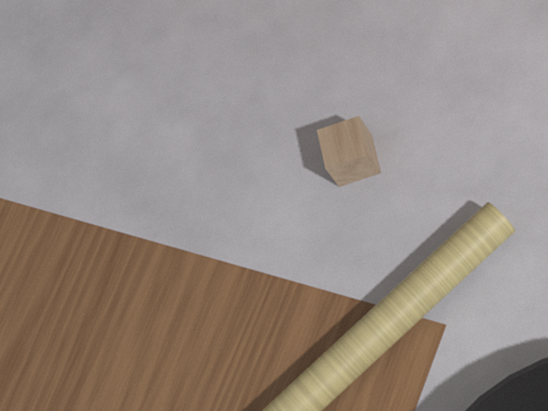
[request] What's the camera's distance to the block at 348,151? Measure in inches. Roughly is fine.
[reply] 39 inches.
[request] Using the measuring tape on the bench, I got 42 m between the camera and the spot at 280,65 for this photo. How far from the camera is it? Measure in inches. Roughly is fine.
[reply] 42 m can't be right. It looks like about 42 inches.
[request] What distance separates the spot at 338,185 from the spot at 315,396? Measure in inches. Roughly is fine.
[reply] 6 inches.
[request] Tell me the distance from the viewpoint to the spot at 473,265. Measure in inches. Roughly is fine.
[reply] 37 inches.
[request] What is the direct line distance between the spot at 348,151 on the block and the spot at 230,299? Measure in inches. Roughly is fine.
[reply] 5 inches.
